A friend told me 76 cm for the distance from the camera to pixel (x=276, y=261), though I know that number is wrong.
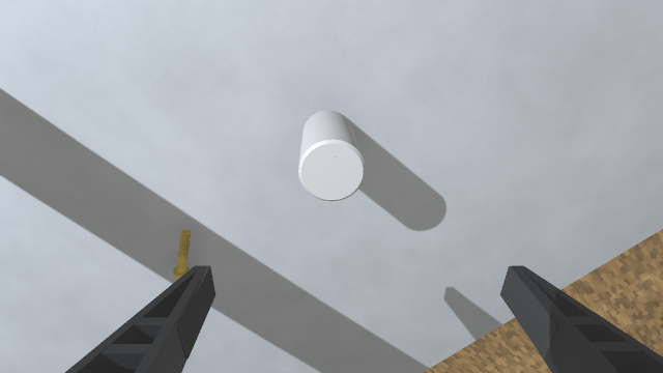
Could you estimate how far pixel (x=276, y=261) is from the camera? Approximately 22.6 cm.
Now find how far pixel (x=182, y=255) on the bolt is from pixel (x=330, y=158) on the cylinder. Looks like 13.8 cm.
